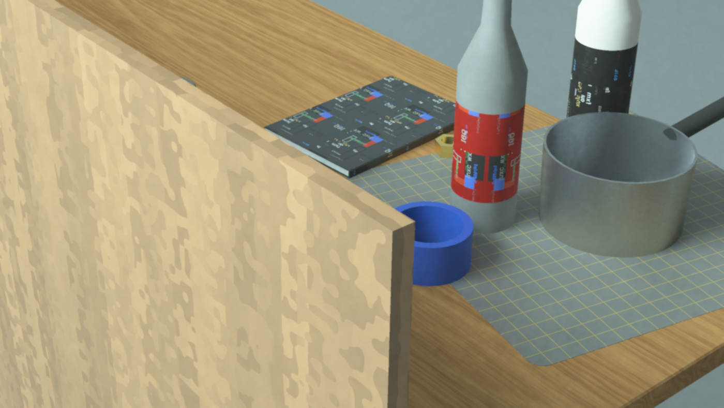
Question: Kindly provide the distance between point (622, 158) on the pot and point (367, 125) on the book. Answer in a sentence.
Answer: As the crow flies, point (622, 158) on the pot to point (367, 125) on the book is 0.33 m.

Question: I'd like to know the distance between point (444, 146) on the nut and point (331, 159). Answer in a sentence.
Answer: In the real scene, point (444, 146) on the nut and point (331, 159) are separated by 0.14 m, point to point.

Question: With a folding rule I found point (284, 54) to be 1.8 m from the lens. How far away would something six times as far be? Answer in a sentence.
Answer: That would be 10.8 m.

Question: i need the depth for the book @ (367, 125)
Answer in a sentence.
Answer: The book @ (367, 125) sits 1.58 m from the camera.

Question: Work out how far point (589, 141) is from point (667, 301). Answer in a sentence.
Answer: A straight line from point (589, 141) to point (667, 301) would be 0.25 m long.

